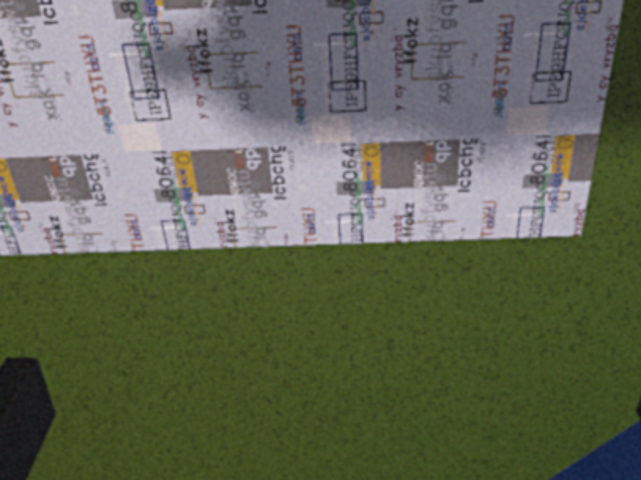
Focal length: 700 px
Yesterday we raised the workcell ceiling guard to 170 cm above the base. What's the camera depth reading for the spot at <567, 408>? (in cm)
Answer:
38.9 cm
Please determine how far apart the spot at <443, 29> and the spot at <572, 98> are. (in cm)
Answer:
6.3 cm
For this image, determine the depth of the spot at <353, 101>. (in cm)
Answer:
29.3 cm
